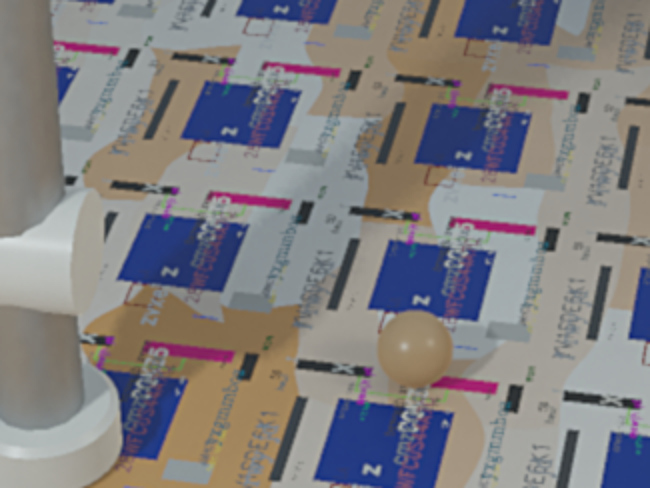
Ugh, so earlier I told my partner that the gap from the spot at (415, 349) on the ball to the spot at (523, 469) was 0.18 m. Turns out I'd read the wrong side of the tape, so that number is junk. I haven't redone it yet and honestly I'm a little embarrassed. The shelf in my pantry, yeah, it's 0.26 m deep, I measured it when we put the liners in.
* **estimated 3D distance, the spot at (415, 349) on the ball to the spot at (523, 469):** 0.09 m.
